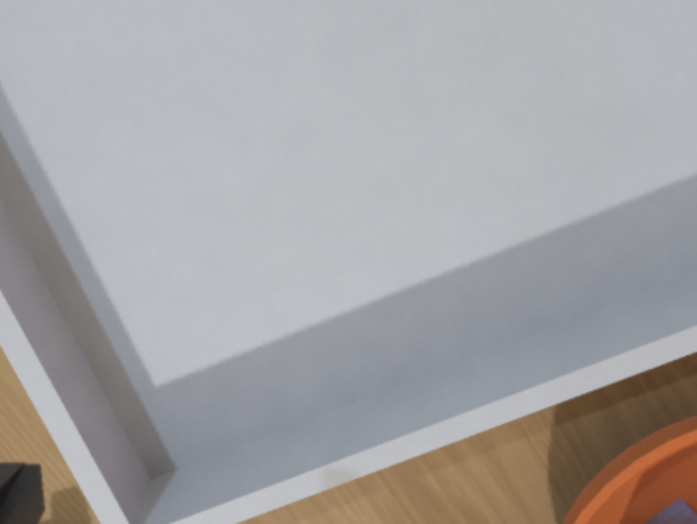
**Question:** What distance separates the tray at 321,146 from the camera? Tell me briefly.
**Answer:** 0.223m.

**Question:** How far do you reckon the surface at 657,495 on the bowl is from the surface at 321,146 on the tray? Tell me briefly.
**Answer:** Roughly 0.143m.

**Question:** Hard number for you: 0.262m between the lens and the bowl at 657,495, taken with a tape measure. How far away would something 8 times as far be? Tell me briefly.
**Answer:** Going by the figure you gave, it's 2.096m.

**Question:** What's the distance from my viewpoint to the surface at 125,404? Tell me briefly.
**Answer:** 0.241m.

